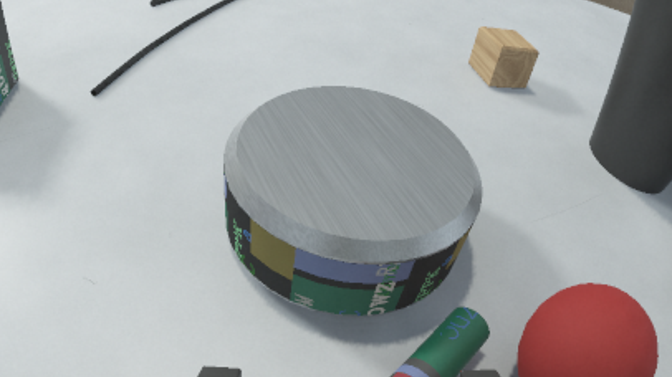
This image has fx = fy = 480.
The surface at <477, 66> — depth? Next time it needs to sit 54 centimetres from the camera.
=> 28 centimetres
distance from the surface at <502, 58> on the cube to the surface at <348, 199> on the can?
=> 17 centimetres
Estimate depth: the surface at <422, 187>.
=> 14 centimetres
